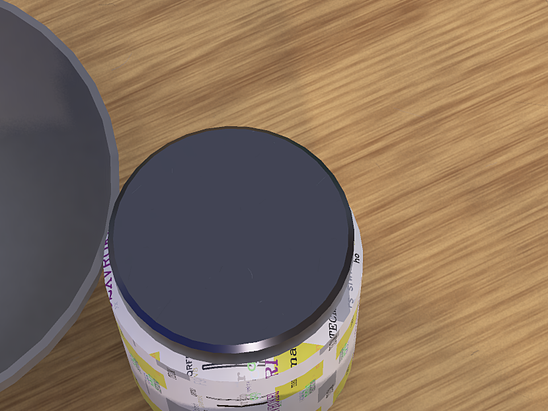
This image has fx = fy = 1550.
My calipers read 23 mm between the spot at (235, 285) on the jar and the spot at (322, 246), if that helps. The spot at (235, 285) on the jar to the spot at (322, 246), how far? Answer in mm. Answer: 23 mm
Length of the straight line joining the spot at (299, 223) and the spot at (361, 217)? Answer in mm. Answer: 91 mm
